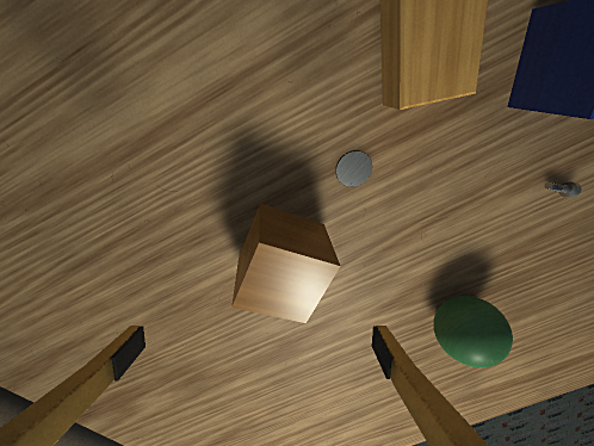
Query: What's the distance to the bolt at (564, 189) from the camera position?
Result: The depth is 194 millimetres.
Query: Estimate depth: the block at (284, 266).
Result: The block at (284, 266) sits about 150 millimetres away.
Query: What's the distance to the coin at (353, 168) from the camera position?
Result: Approximately 176 millimetres.
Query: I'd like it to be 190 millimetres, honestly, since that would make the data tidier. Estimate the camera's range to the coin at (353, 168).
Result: Looks like 176 millimetres.
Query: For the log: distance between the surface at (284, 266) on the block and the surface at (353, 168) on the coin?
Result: Around 79 millimetres, point to point.
